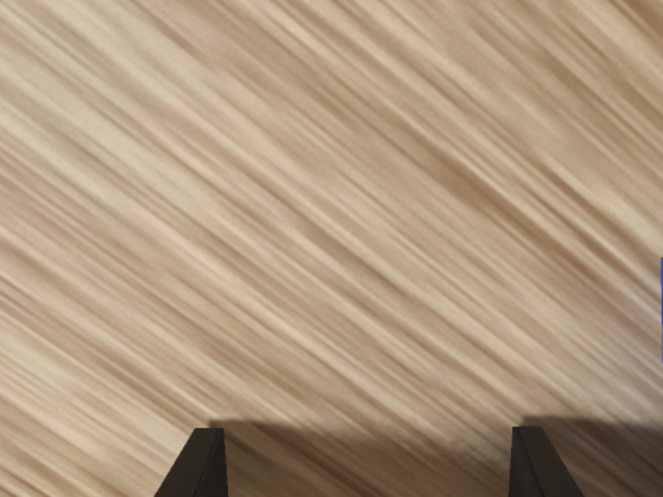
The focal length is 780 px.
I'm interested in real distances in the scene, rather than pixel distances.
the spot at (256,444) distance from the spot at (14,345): 54 mm
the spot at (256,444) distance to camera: 167 mm
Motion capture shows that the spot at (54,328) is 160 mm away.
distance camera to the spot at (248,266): 155 mm
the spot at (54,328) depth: 160 mm
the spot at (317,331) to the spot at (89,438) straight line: 54 mm
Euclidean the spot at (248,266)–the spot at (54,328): 42 mm
